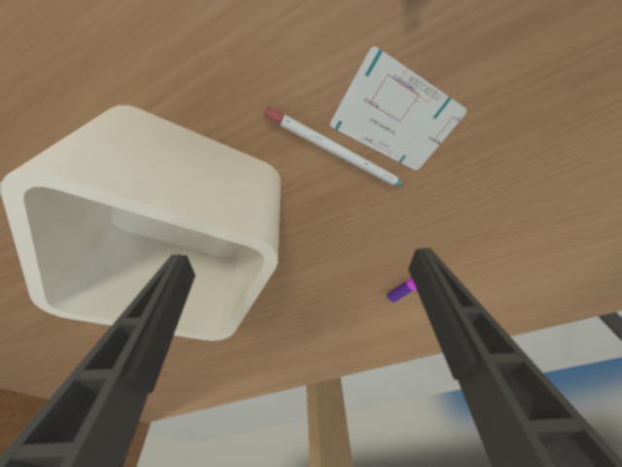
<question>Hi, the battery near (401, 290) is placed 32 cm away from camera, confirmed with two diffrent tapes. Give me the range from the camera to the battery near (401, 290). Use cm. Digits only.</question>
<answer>32</answer>
